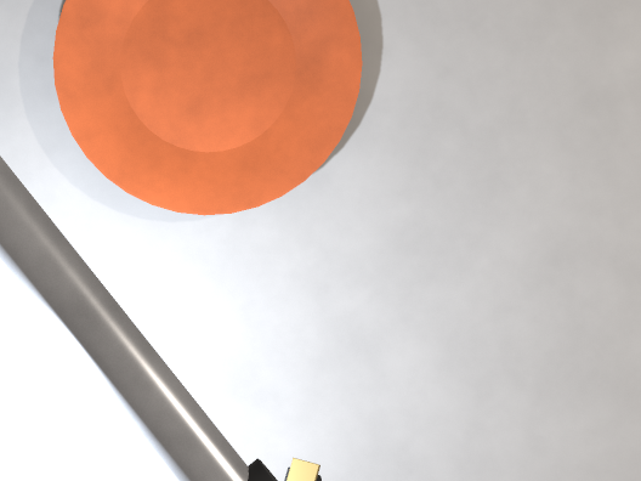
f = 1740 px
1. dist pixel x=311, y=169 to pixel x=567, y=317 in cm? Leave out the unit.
25
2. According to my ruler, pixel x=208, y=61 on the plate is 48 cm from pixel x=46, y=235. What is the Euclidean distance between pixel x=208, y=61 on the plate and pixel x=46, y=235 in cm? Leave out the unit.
48
